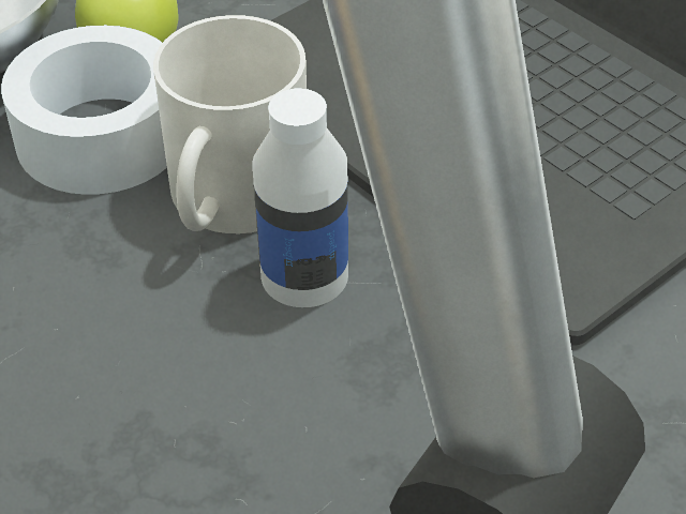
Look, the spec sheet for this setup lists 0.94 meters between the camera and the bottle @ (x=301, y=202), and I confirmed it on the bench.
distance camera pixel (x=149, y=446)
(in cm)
93.2cm from the camera.

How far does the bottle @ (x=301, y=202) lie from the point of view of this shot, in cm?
That's 94cm.

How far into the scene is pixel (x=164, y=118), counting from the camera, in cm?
The depth is 102.7cm.

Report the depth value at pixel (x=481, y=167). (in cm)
Depth: 57cm.

